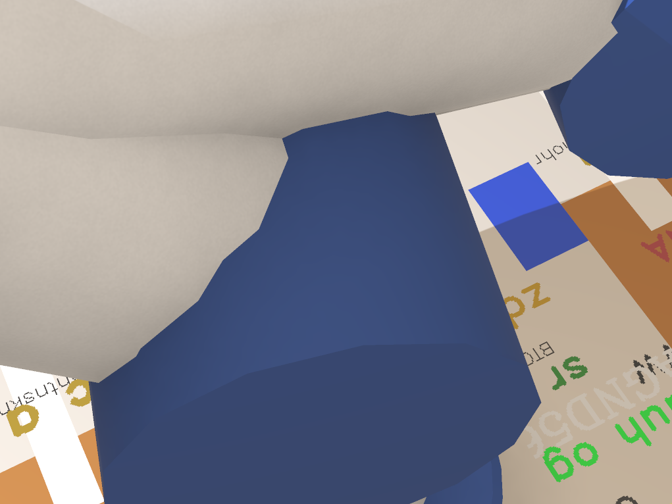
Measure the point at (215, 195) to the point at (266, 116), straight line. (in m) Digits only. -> 0.021
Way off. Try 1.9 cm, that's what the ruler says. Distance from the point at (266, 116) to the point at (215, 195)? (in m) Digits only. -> 0.019
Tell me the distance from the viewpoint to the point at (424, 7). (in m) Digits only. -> 0.224
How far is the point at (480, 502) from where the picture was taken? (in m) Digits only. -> 0.383
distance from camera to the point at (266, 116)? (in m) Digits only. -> 0.216
